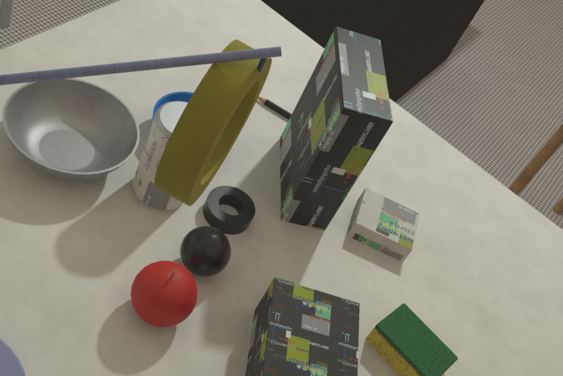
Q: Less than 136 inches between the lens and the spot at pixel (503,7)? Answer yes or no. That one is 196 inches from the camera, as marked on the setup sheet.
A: No.
